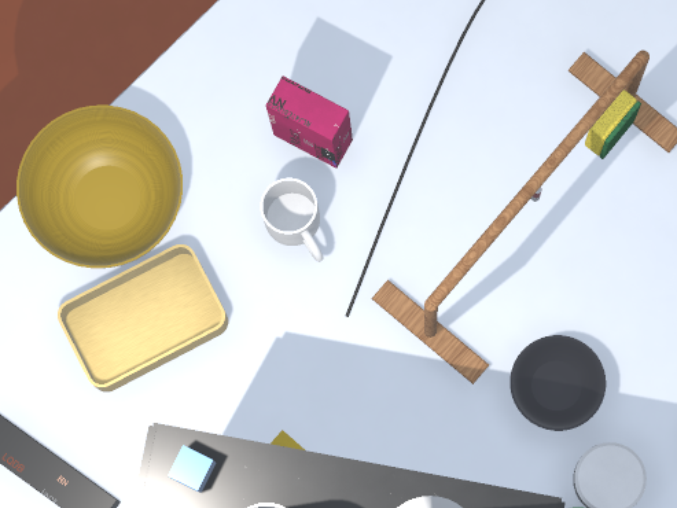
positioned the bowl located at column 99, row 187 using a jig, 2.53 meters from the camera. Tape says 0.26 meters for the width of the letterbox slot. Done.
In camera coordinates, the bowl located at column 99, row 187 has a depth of 2.53 meters.
